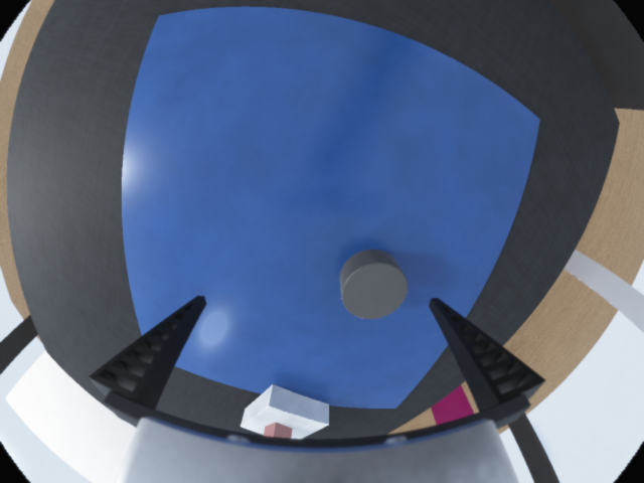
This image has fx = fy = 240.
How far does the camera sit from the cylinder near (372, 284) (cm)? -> roughly 17.7 cm
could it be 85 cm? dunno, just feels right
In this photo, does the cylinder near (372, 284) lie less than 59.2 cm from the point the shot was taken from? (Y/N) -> Y
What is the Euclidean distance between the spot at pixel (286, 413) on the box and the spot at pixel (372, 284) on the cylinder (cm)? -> roughly 21 cm
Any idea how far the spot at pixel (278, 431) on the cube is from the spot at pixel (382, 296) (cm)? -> roughly 24.3 cm
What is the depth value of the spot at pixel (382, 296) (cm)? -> roughly 18.2 cm
